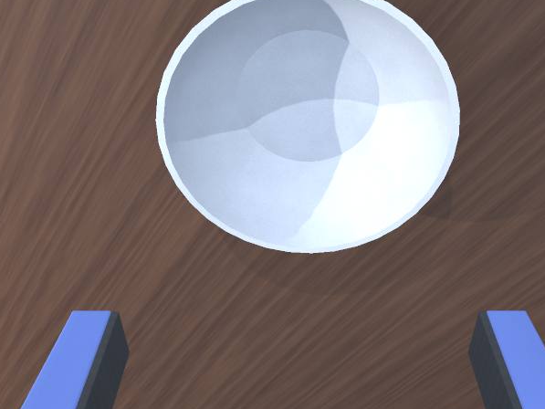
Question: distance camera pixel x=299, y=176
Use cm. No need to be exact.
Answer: 27 centimeters

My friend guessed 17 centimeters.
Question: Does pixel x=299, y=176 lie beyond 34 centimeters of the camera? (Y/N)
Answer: N

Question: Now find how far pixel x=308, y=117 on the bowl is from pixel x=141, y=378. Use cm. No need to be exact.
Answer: 23 centimeters

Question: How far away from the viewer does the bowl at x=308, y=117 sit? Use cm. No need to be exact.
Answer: 25 centimeters

